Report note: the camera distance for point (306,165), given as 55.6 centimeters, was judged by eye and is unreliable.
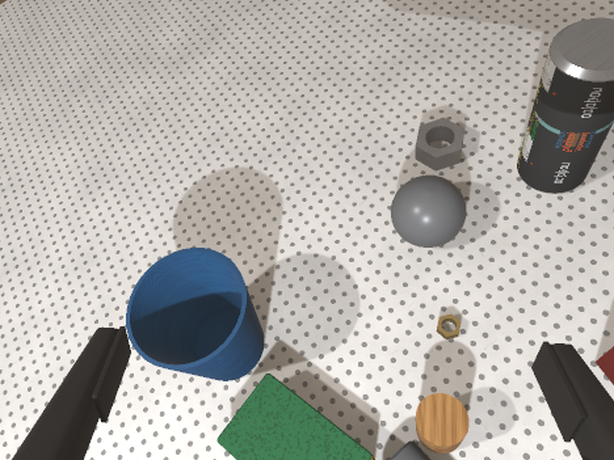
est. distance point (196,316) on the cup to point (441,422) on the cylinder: 20.6 centimeters
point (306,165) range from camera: 49.3 centimeters
